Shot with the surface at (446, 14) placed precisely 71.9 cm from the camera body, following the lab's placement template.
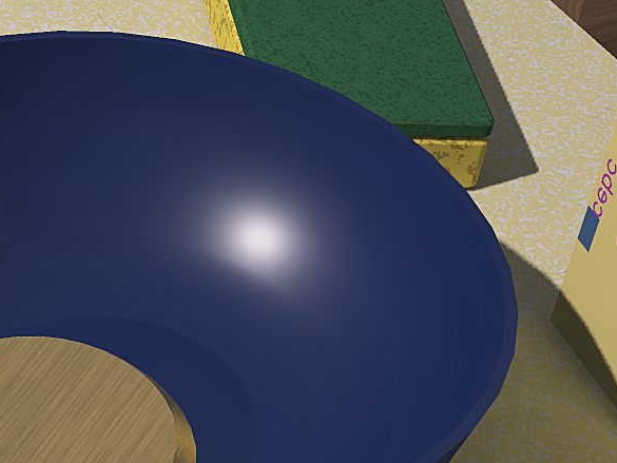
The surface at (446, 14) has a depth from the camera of 71.9 cm.
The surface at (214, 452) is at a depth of 57.8 cm.
